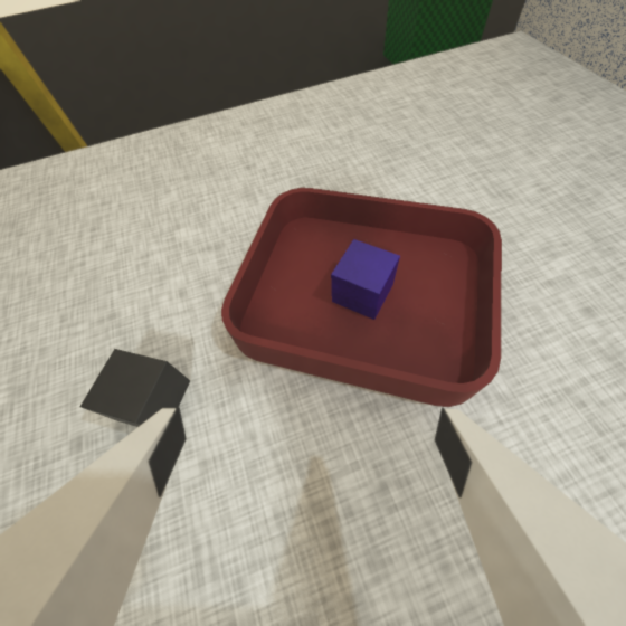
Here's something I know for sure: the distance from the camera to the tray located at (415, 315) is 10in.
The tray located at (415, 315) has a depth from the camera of 10in.
